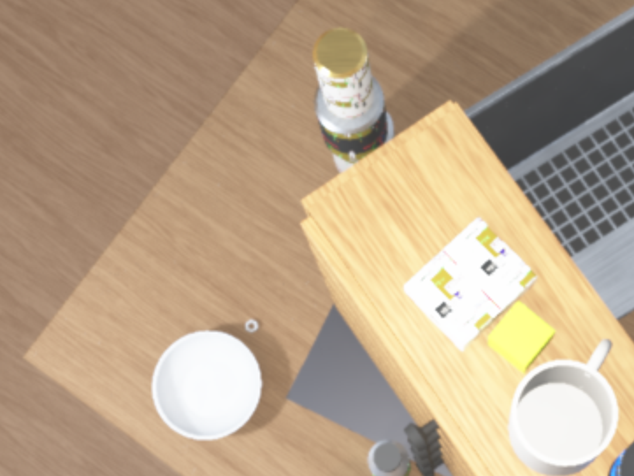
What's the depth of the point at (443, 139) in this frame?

1.43 m

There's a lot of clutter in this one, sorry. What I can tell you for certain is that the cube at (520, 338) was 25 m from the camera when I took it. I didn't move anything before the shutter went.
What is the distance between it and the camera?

Roughly 1.34 m. The 25 m figure must have the wrong number or unit.

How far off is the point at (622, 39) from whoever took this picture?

1.71 m

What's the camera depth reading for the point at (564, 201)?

1.83 m

